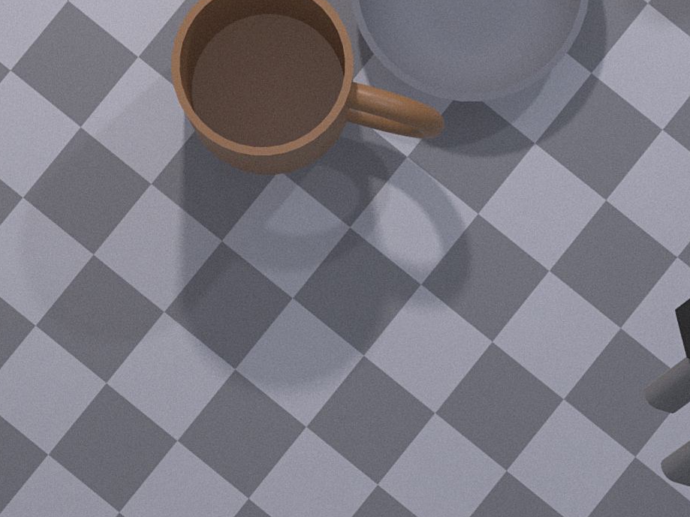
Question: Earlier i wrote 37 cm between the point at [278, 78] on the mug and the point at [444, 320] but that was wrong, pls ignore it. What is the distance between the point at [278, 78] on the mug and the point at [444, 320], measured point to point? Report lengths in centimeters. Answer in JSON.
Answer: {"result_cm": 11.5}

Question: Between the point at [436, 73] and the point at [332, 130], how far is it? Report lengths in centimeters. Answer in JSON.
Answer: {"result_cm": 6}

